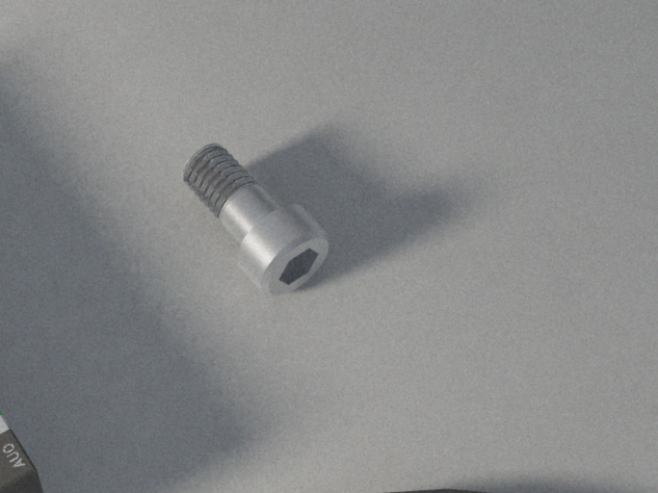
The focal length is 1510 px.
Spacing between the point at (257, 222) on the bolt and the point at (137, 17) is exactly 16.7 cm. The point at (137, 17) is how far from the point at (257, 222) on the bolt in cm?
16.7 cm
